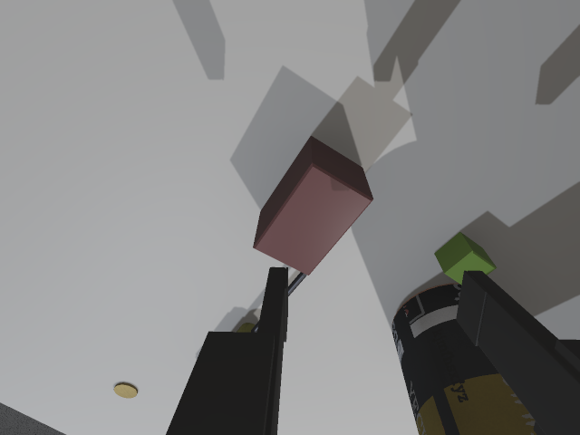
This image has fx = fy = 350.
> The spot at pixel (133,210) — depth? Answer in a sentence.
The depth at the spot at pixel (133,210) is 0.207 m.
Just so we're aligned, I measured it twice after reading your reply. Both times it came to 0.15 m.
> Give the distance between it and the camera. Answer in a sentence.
The z-distance from the camera to the spot at pixel (133,210) is 0.15 m.
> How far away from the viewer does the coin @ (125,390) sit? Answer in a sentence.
Relative to the camera, the coin @ (125,390) sits at a depth of 0.216 m.
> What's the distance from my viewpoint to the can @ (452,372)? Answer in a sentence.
The z-distance from the camera to the can @ (452,372) is 0.129 m.
